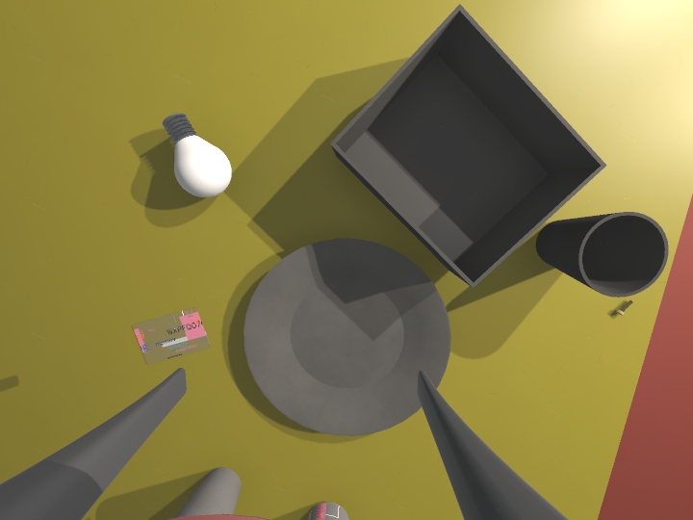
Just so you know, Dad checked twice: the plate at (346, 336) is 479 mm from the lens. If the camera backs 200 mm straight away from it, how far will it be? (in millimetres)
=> 679
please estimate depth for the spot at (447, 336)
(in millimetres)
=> 451
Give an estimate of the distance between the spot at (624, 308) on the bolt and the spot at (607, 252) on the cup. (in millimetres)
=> 106
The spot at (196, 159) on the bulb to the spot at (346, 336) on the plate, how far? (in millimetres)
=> 290
